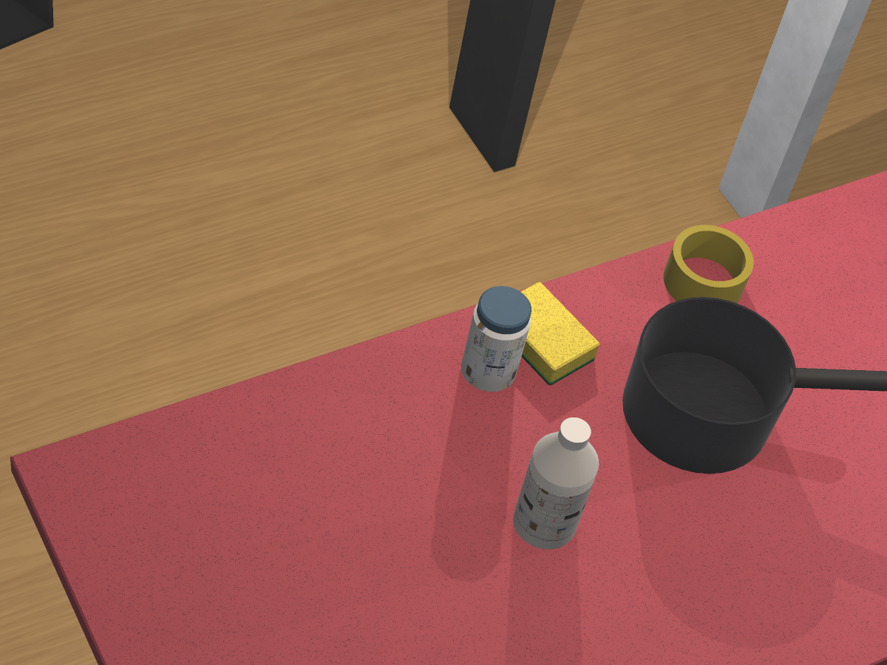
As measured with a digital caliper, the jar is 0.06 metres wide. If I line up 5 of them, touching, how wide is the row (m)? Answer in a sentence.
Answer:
That would be 0.3 metres.
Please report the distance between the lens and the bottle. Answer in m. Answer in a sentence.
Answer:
The camera is separated from the bottle by 1.79 metres.
